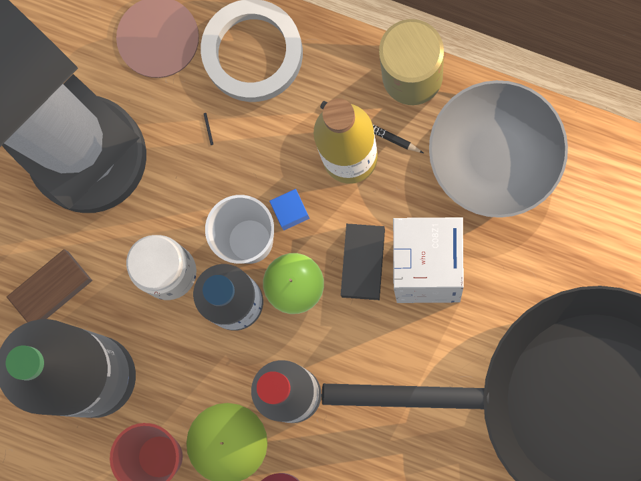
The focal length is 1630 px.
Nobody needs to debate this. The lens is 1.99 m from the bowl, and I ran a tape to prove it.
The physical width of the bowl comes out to 0.17 m.
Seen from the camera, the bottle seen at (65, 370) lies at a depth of 1.67 m.
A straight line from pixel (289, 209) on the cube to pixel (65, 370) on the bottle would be 0.39 m long.
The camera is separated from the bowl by 1.99 m.
